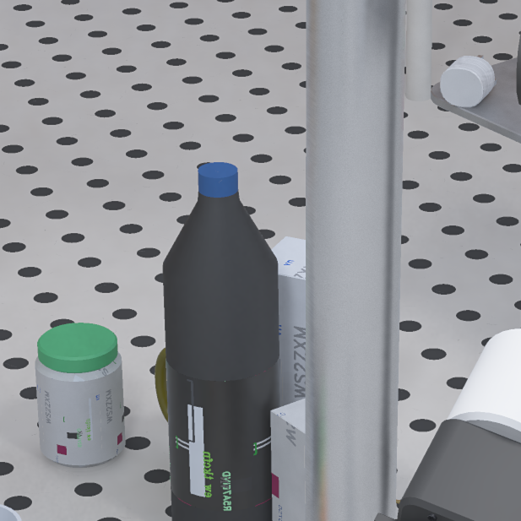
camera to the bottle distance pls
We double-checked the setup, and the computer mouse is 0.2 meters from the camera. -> 2.02 meters
